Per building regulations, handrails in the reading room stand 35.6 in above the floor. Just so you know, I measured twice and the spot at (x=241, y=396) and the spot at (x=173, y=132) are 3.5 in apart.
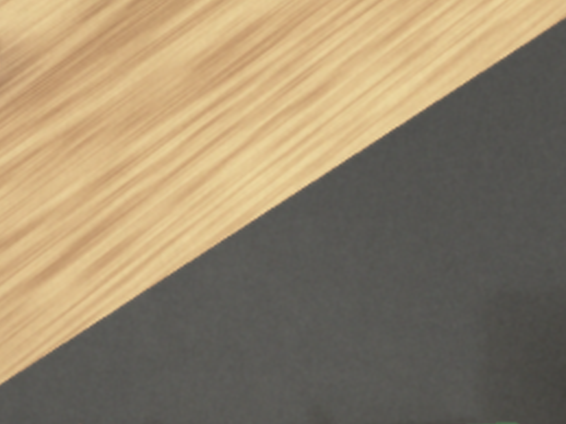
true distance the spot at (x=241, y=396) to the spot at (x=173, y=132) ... 3.5 in.
